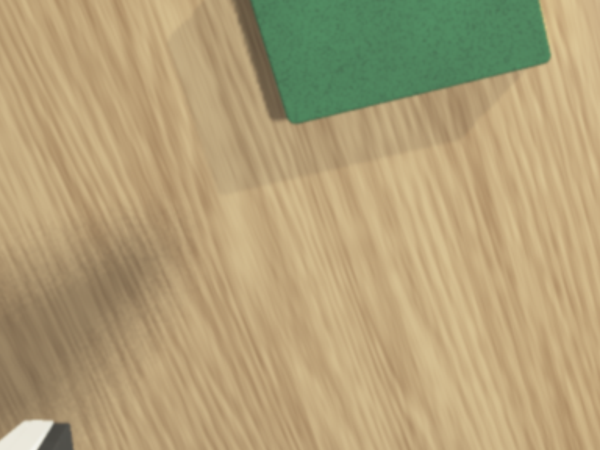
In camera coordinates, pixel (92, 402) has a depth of 20 inches.
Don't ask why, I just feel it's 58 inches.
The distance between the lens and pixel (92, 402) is 20 inches.
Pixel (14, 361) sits 20 inches from the camera.
